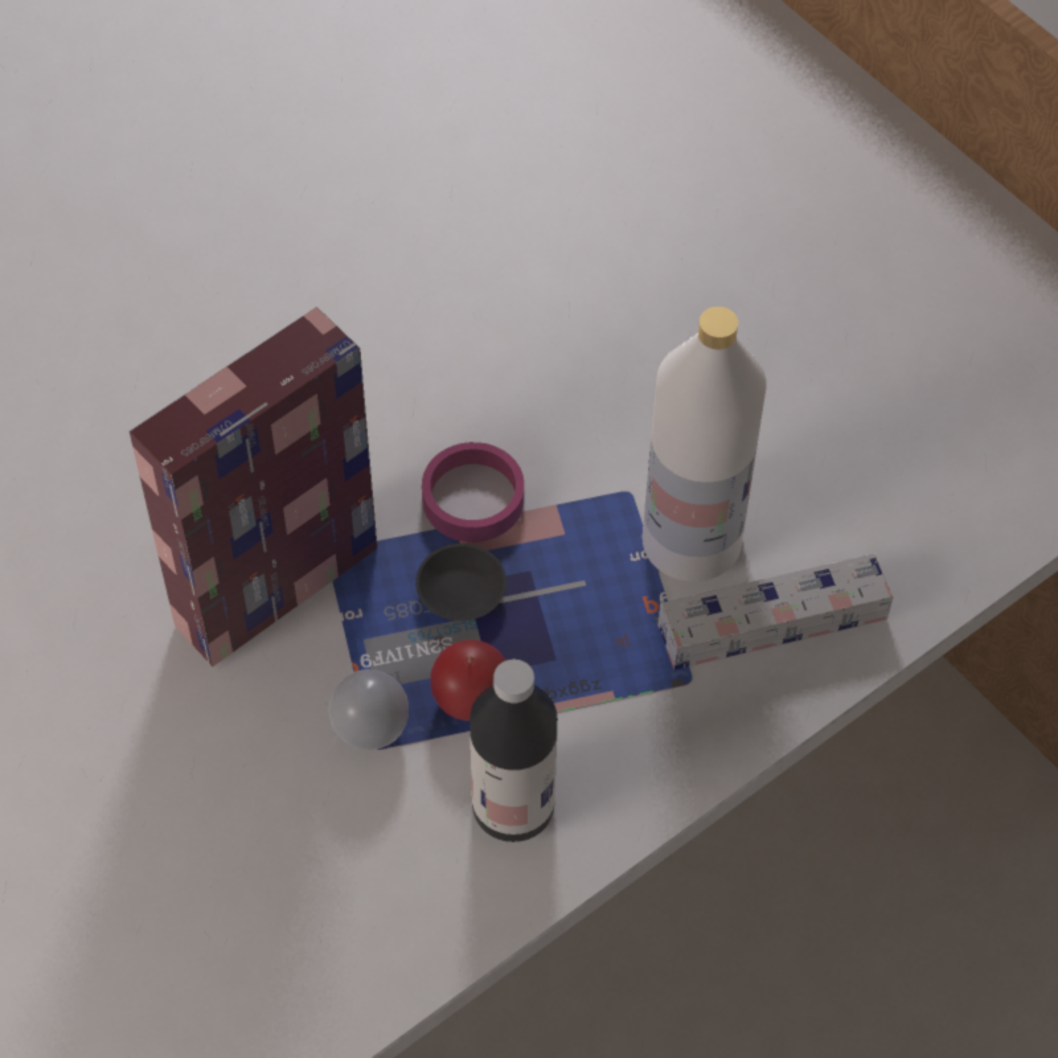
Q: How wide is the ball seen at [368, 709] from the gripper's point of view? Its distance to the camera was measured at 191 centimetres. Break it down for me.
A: Distance = 191.0 cm (your figure)
Opposite edges: (329, 709), (407, 709)
Apparent size = 407 - 329 = 78 px
Focal length ~ 2330 px
Real size = distance * apparent size / focal length = 191.0 * 78 / 2330 = 6.4 cm
